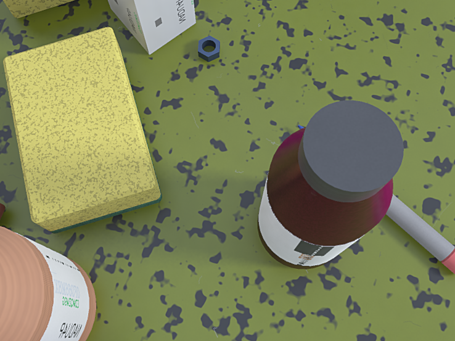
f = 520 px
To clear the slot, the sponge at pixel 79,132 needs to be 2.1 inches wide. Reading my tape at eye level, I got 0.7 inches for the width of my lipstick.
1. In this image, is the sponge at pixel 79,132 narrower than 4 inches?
Yes.
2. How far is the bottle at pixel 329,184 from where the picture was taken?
6.1 inches.
